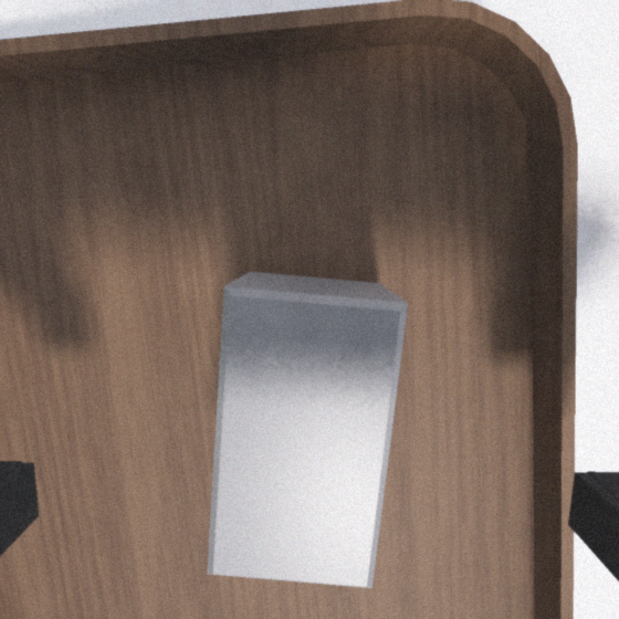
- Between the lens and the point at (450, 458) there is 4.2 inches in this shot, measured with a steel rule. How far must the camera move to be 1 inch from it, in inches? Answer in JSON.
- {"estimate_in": 3.2}
